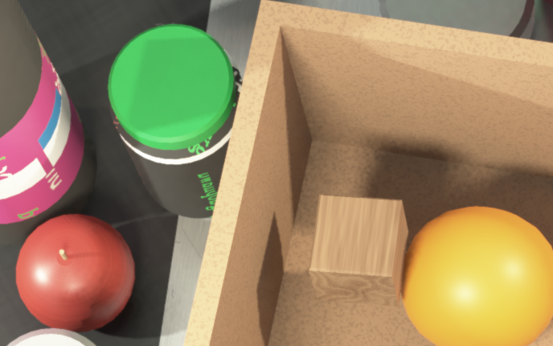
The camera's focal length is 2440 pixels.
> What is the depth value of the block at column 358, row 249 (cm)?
123 cm
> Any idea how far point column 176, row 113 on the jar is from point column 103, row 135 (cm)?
14 cm
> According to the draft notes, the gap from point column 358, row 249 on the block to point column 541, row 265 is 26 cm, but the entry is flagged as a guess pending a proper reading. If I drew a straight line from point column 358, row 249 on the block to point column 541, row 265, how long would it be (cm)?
10 cm
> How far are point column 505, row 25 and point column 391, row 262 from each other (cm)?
18 cm
